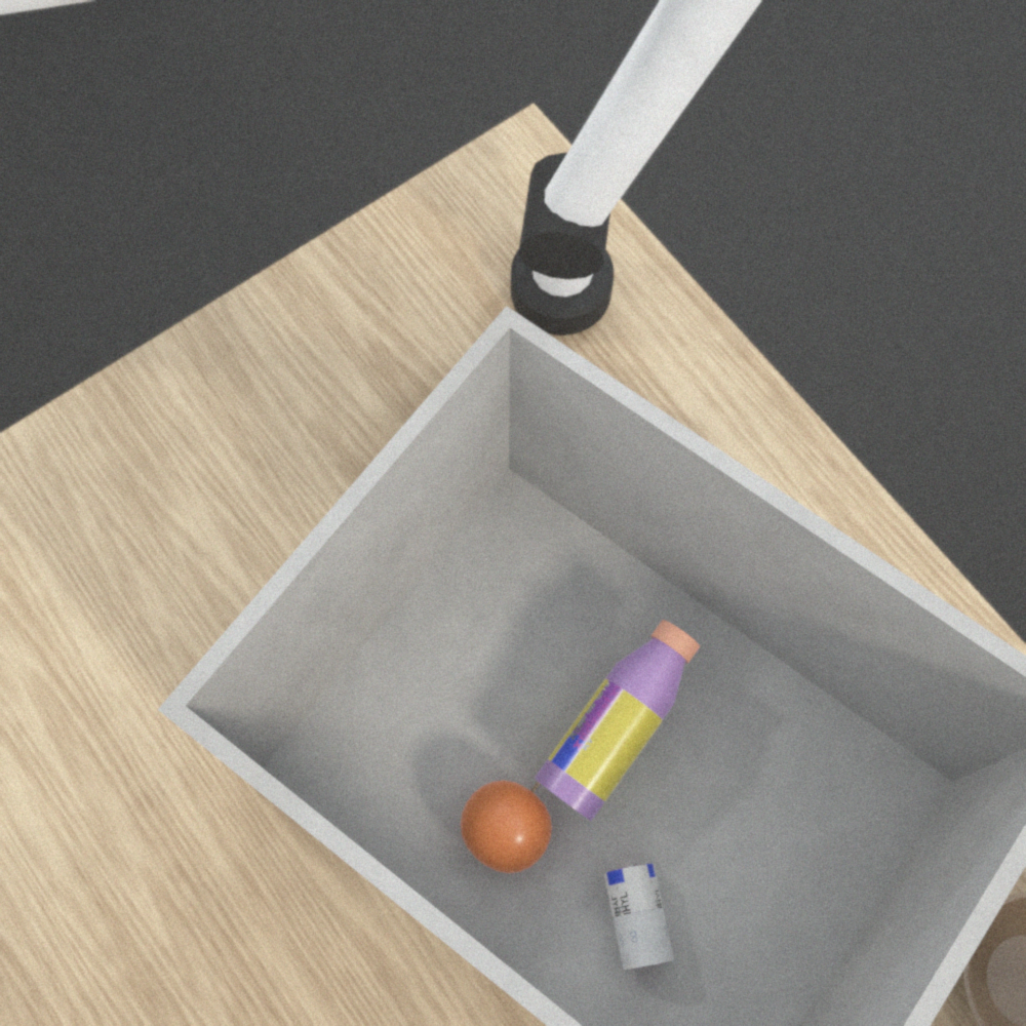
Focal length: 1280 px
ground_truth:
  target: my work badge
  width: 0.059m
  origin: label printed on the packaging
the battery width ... 0.032m.
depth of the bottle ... 0.808m.
